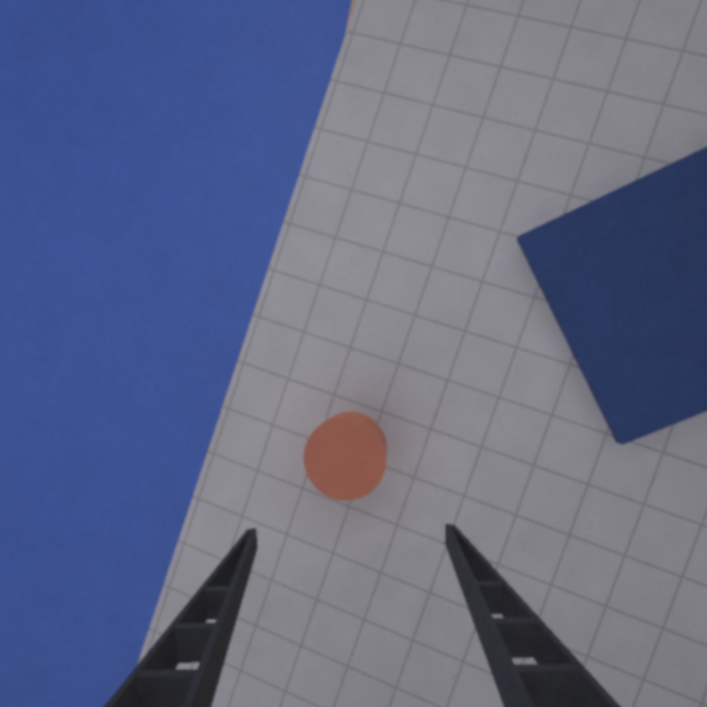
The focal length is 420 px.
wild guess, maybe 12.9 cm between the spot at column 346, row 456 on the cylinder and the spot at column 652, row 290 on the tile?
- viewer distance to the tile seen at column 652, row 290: 18.9 cm
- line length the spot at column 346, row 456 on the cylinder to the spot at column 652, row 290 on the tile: 15.1 cm
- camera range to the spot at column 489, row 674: 19.2 cm
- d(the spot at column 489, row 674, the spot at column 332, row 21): 125.7 cm
